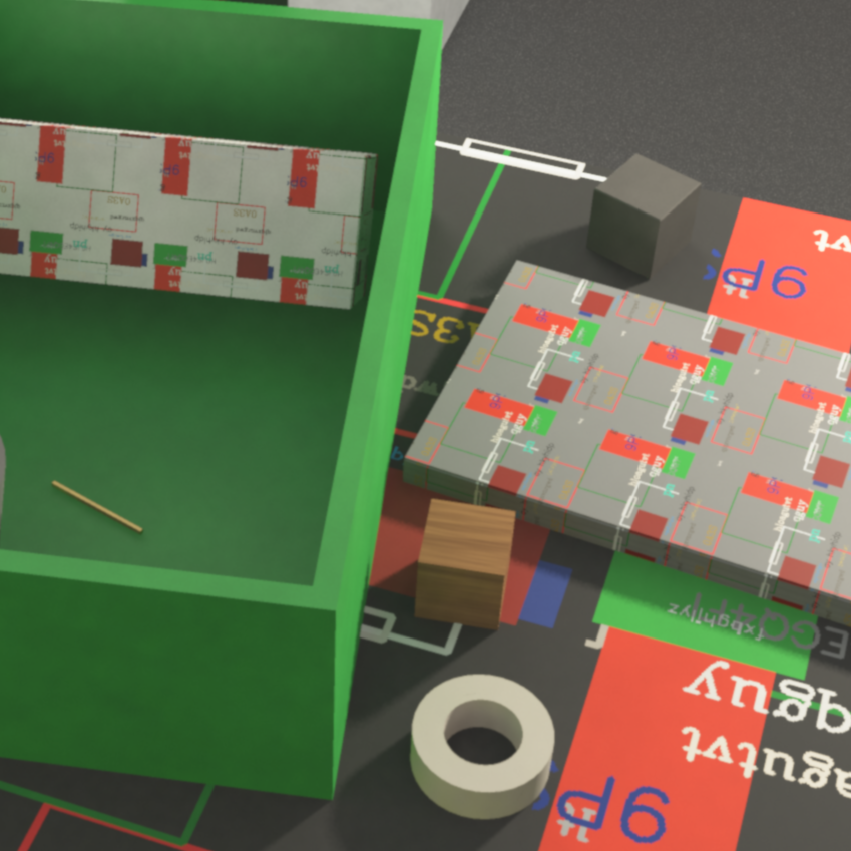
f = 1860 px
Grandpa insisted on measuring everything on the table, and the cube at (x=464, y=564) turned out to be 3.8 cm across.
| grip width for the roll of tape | 5.6 cm |
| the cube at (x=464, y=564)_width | 3.8 cm |
